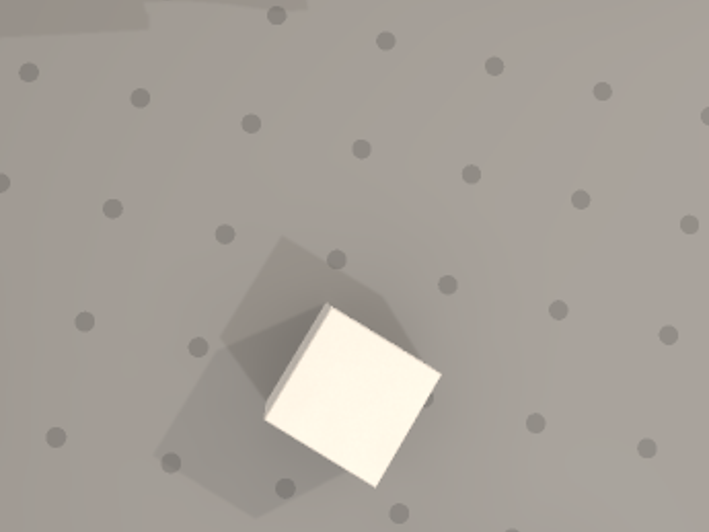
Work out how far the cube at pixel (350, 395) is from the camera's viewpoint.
roughly 8.1 inches
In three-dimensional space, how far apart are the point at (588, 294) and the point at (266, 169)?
roughly 3.3 inches
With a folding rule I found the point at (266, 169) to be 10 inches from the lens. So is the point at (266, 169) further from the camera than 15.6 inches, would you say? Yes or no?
no
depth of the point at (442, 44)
roughly 10.1 inches
